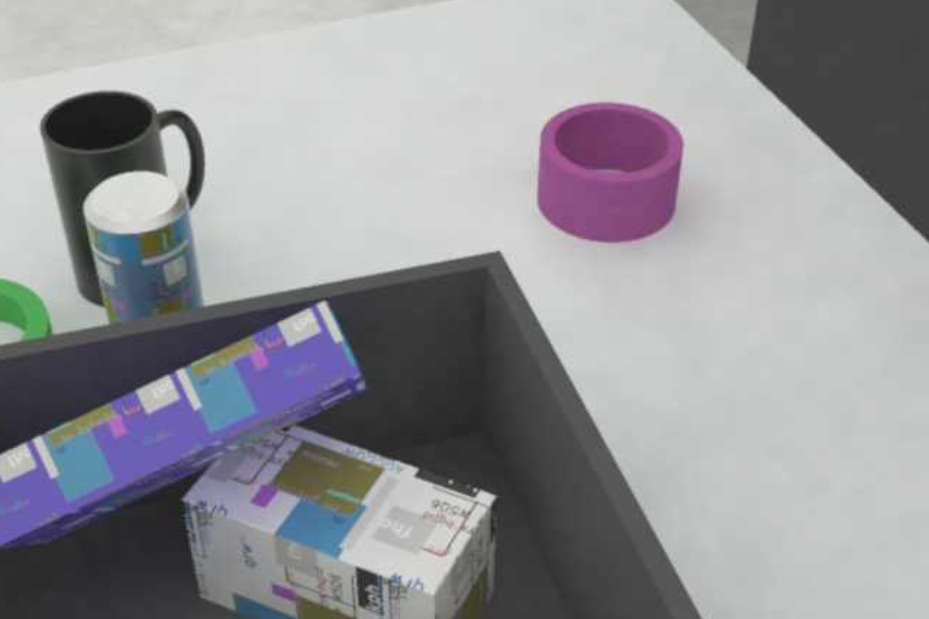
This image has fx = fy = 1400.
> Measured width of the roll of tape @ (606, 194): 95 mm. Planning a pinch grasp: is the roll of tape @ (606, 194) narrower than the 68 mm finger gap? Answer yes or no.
No
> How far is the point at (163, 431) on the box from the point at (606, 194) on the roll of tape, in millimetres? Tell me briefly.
Straight line: 417 mm.
